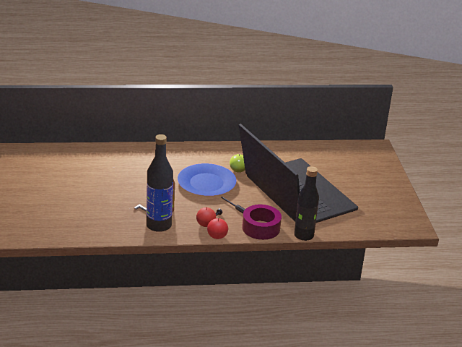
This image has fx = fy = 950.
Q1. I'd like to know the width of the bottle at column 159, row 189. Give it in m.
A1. Probably around 0.07 m.

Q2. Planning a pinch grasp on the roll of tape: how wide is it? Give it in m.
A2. About 0.11 m across.

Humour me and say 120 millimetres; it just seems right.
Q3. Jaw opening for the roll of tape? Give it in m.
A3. roughly 0.11 m

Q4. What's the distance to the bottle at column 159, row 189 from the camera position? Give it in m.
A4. The depth is 2.71 m.

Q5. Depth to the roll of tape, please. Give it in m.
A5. 2.77 m from the camera.

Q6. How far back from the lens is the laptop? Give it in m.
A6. About 2.8 m from the camera.

